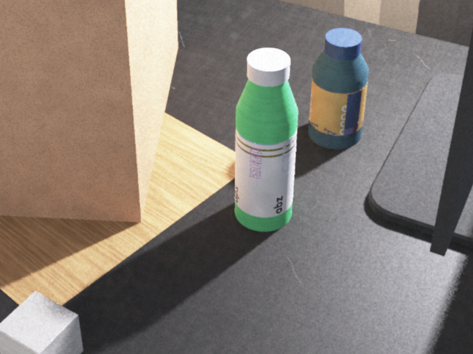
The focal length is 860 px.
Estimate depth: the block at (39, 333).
538 mm
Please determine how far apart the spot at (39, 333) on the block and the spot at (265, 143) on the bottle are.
201 mm
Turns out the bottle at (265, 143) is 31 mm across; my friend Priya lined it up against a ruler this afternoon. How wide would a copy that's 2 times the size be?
62 mm
